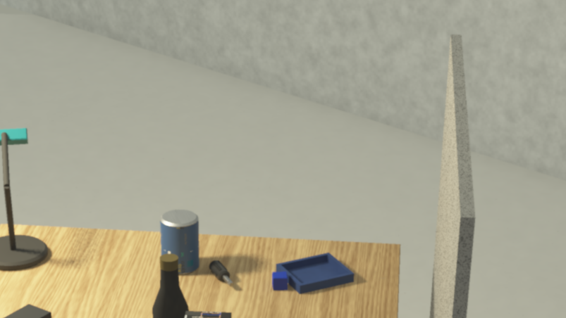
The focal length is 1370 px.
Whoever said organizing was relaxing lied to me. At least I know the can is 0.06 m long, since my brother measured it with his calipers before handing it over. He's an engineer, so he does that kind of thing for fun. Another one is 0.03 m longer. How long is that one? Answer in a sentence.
It works out to 0.09 m.

